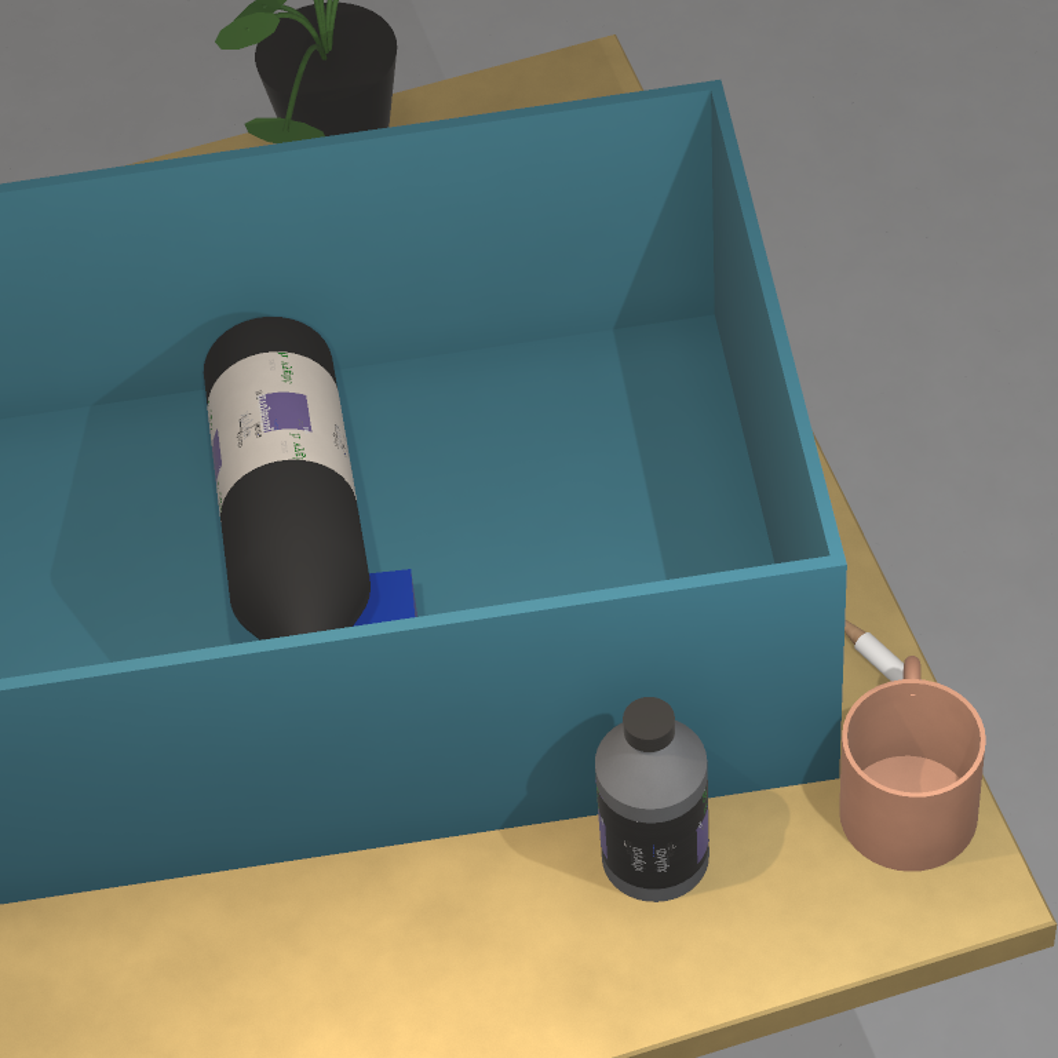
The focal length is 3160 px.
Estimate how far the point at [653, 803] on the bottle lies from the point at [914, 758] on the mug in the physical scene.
0.21 m
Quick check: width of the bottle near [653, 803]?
0.06 m
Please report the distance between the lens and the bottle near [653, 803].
1.83 m
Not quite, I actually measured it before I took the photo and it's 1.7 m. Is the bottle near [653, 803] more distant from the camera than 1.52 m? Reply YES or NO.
YES
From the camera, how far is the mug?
1.82 m
